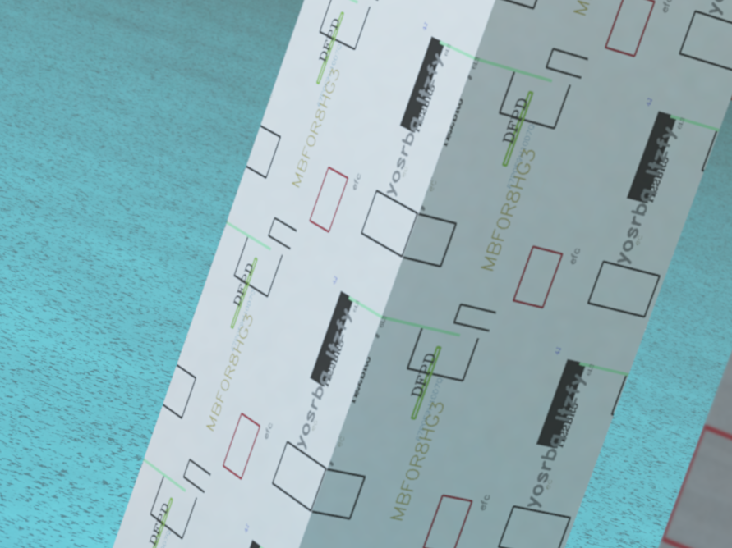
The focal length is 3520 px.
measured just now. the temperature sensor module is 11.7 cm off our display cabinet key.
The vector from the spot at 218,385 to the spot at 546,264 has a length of 7.9 cm.
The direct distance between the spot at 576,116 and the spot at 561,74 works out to 1.1 cm.
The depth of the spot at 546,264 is 74.5 cm.
